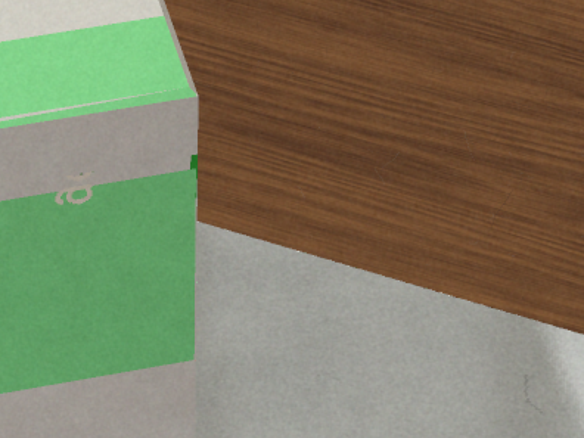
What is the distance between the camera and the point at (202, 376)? Somewhere near 0.644 m.
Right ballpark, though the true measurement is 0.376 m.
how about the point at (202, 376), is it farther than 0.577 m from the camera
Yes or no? No
